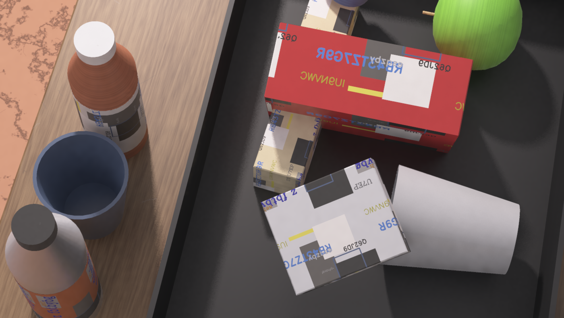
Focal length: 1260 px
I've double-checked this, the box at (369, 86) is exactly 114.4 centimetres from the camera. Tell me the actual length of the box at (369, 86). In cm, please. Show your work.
Depth ≈ 114.4 cm, as given
Opposite edges: (270, 68), (464, 107)
Span in pixels = √((464 - 270)² + (107 - 68)²) = 198 px
Real span = depth · span in pixels / focal length = 114.4 · 198 / 1260 = 18.0 cm
